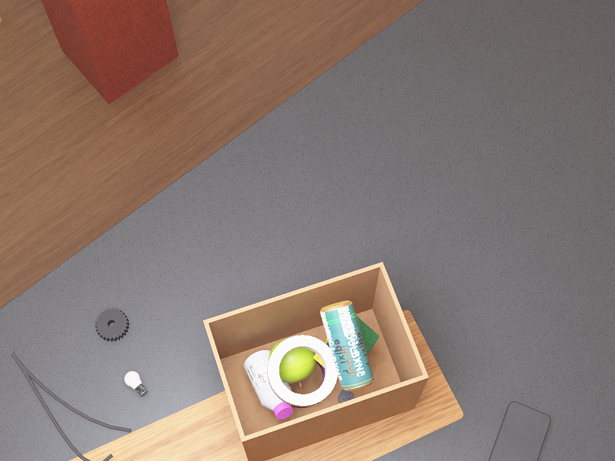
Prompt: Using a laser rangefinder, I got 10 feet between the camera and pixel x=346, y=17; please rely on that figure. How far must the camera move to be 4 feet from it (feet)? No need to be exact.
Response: 6 feet

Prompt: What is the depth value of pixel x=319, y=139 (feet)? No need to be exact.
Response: about 7 feet

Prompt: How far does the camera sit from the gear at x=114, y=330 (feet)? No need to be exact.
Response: about 6 feet

